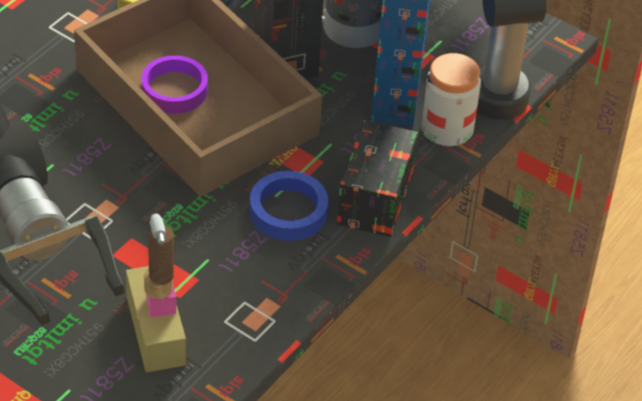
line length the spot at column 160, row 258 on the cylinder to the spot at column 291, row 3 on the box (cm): 49
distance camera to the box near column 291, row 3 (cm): 257
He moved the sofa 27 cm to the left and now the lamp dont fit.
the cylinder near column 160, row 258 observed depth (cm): 225
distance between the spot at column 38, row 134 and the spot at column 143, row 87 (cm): 16
